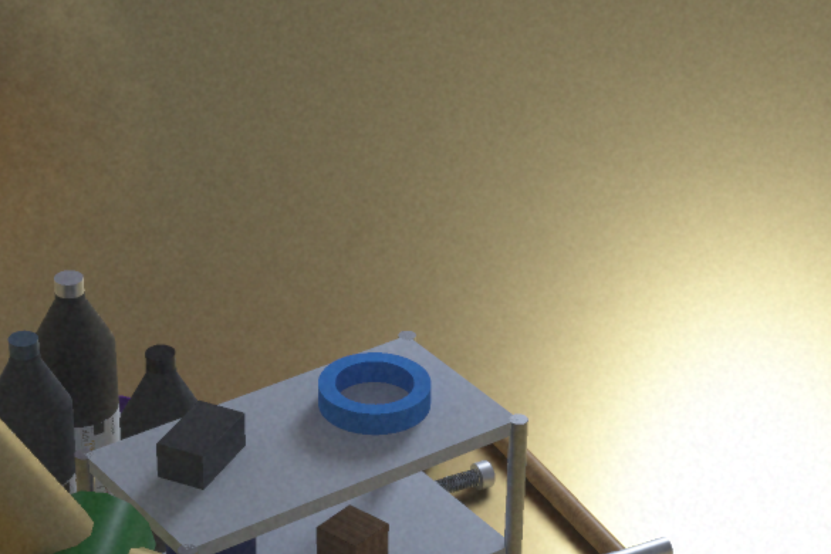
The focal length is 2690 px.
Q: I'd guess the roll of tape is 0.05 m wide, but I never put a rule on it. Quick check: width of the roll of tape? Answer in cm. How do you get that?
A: Depth ≈ 254.5 cm
Endpoints: (318, 393), (429, 393)
Size in the image = 429 − 318 = 111 px
Real size = depth × size in the image ÷ focal length = 254.5 × 111 ÷ 2690 = 10.5 cm
